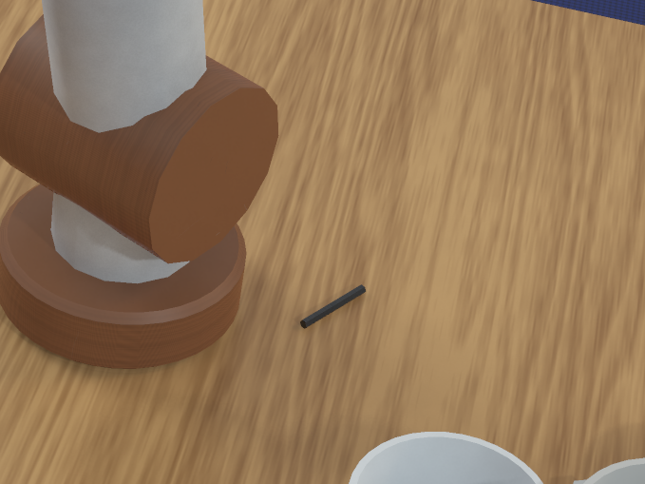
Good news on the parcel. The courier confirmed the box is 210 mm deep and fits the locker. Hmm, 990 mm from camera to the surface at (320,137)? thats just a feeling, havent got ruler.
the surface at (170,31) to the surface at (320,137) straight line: 273 mm
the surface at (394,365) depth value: 990 mm
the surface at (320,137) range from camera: 1128 mm
